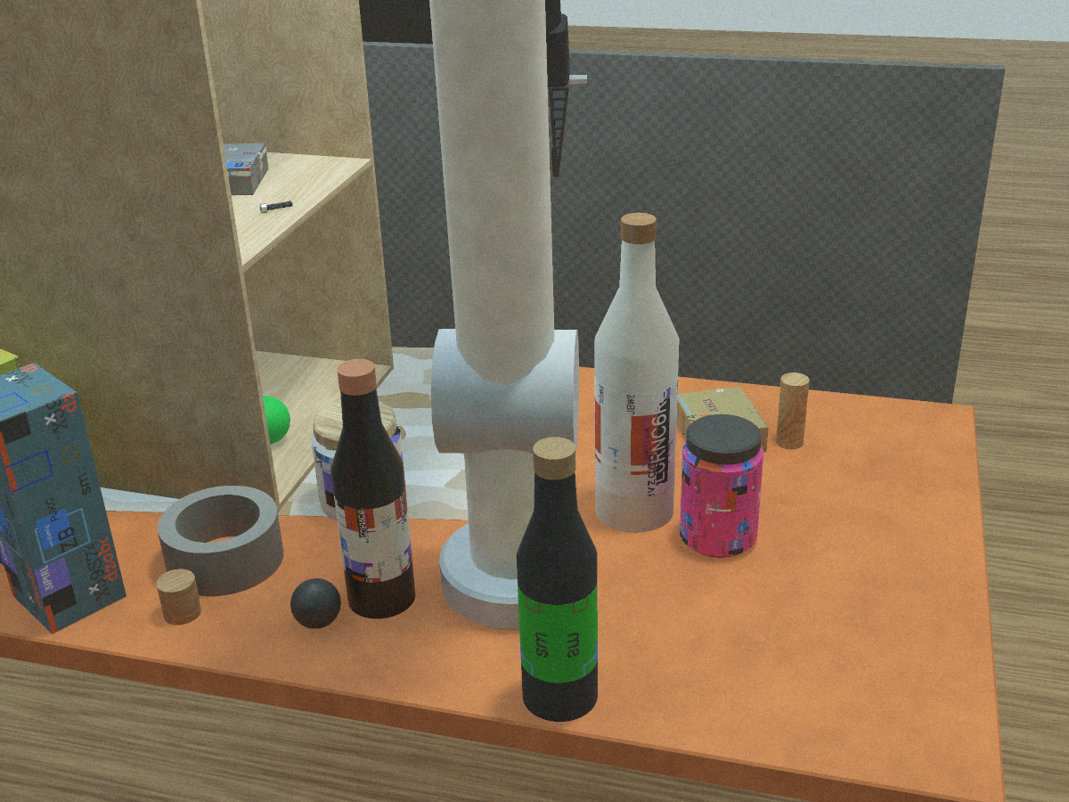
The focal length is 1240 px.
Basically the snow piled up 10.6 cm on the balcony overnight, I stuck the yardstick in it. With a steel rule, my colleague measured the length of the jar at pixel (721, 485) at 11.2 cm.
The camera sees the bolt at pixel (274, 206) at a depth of 104.2 cm.
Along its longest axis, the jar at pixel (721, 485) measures 11.2 cm.
